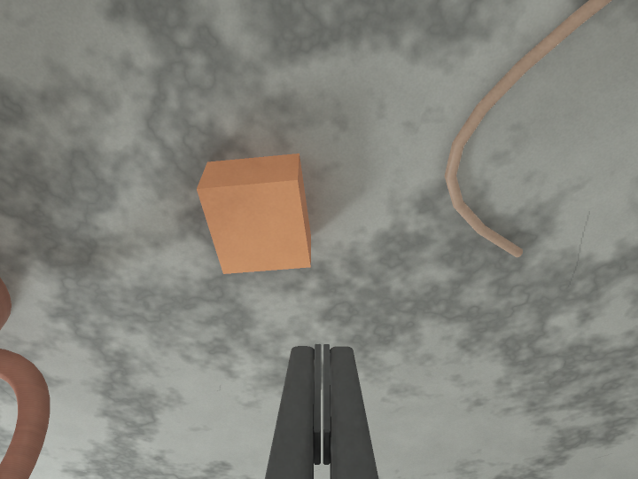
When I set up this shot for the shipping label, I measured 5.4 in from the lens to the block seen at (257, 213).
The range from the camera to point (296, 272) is 6.9 in.
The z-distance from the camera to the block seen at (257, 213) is 5.4 in.
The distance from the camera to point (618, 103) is 5.2 in.
